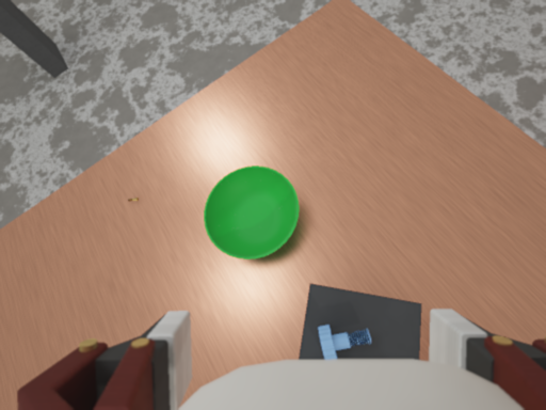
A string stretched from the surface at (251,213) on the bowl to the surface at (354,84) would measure 285 mm.
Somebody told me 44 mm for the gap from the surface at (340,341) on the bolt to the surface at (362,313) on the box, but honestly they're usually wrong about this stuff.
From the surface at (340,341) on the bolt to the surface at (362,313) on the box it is 47 mm.
